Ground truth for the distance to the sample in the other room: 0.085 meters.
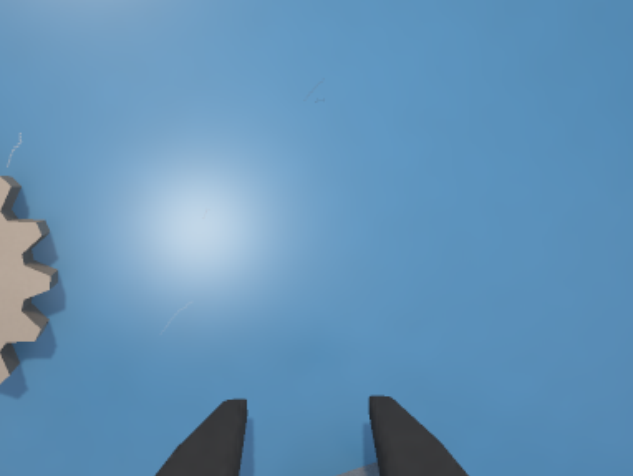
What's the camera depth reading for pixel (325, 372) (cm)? 12.9 centimeters
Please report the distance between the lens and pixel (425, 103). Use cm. 12.8 centimeters
